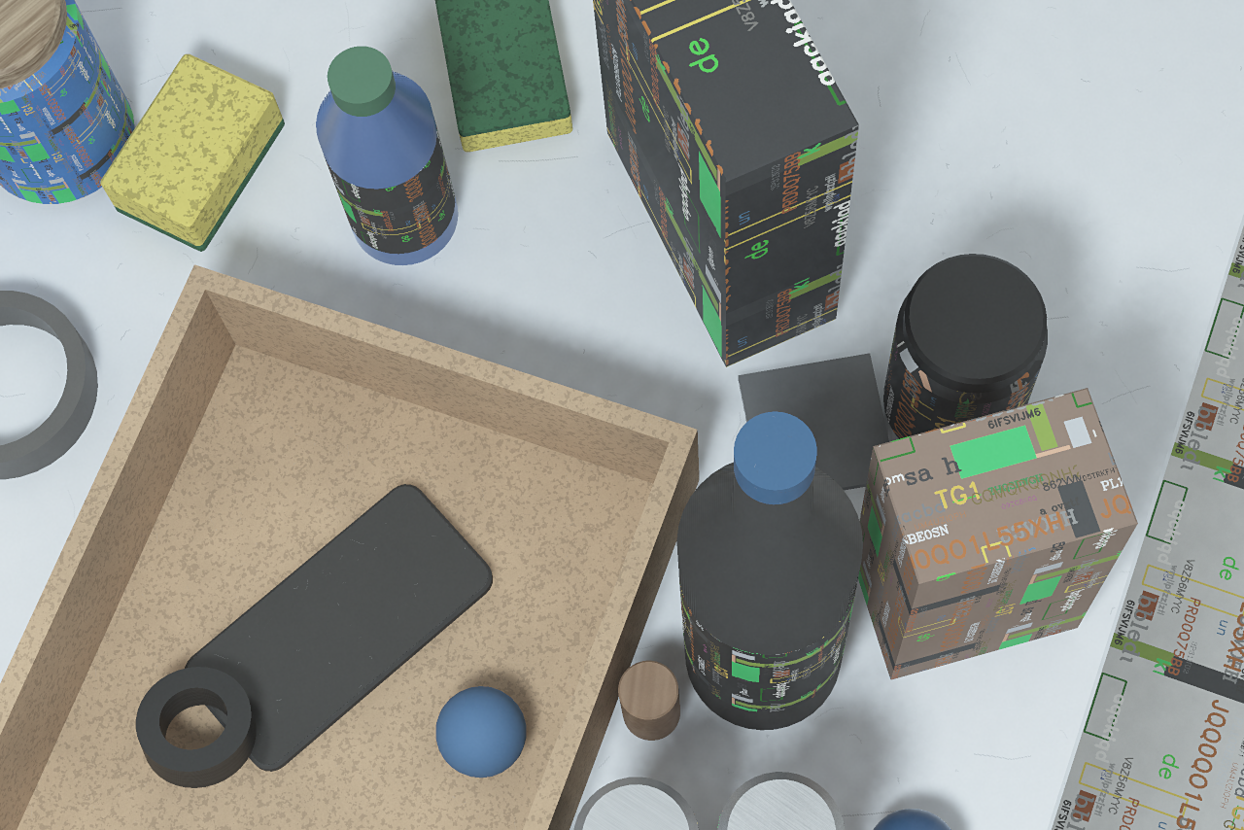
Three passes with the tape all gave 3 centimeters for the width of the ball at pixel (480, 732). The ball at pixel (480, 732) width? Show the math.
Real size ≈ 3.0 cm (your figure)
No estimate is needed, so the answer is 3.0 cm.
